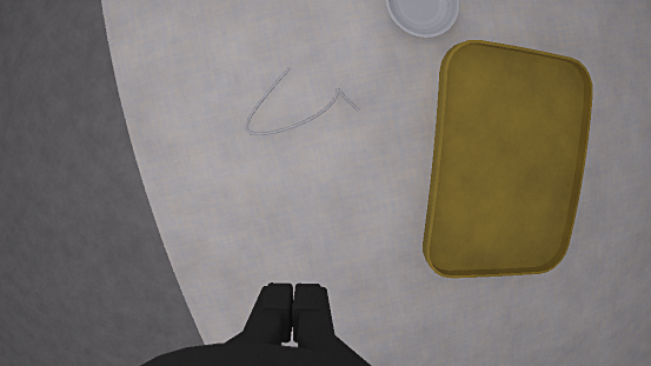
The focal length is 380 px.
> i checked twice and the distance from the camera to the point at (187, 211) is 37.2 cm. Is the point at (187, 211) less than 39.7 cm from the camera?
Yes.
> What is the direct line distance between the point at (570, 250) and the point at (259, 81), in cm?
40.6 cm.
